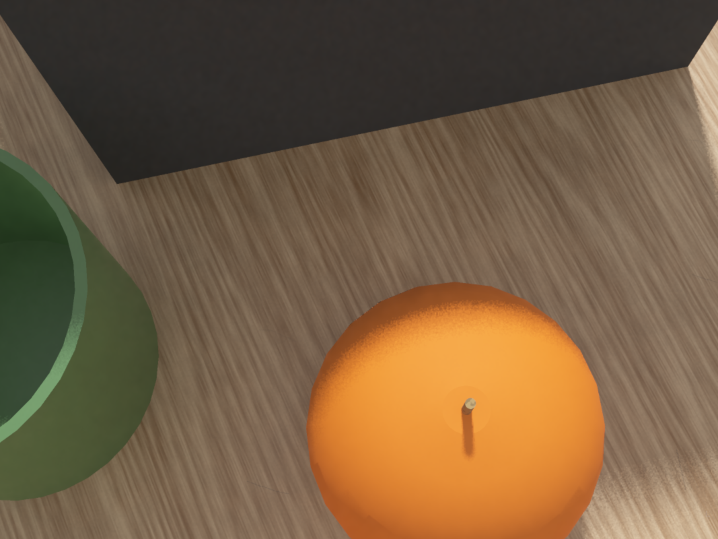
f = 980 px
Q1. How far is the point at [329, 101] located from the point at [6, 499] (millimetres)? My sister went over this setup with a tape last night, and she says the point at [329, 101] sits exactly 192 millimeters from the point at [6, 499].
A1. 192 millimeters.

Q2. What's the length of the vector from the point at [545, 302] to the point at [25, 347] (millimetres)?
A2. Approx. 205 millimeters.

